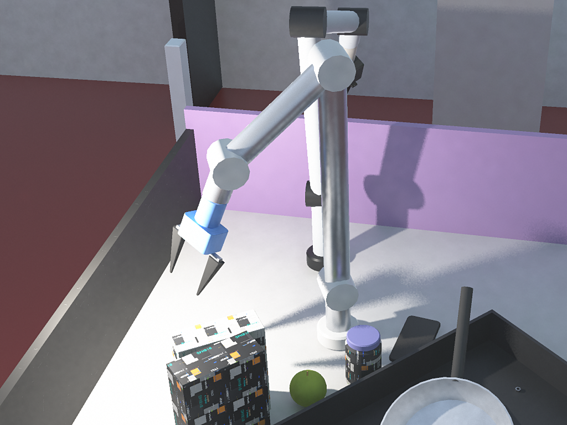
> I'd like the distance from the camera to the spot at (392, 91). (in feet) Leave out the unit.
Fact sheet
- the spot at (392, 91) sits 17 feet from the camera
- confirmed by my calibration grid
17
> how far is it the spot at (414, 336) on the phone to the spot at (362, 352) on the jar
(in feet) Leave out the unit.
0.8
